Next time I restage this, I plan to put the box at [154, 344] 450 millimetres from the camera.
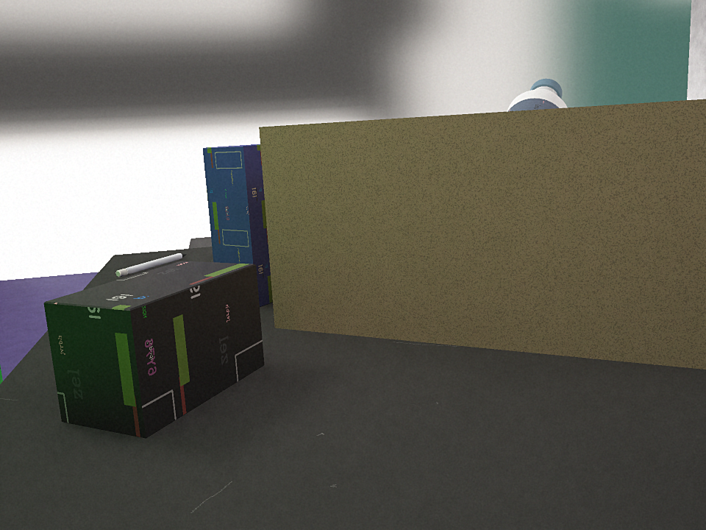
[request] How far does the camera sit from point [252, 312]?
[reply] 456 millimetres.
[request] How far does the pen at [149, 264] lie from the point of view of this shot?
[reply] 862 millimetres.
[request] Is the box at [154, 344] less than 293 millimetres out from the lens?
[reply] No.
